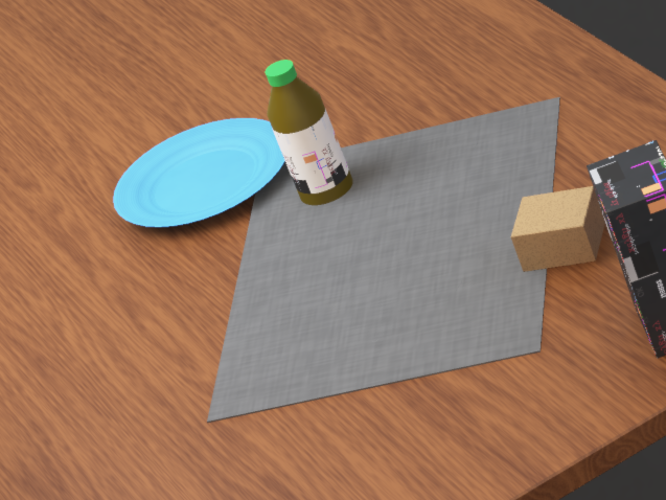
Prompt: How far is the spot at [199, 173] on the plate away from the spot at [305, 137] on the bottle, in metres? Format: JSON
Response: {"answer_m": 0.21}

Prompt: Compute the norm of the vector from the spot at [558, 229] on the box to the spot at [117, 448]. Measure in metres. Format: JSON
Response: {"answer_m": 0.47}

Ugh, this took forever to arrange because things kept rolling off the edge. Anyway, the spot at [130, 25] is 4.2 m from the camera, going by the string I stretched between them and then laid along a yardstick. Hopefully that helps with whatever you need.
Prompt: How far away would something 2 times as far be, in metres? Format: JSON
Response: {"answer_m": 8.4}

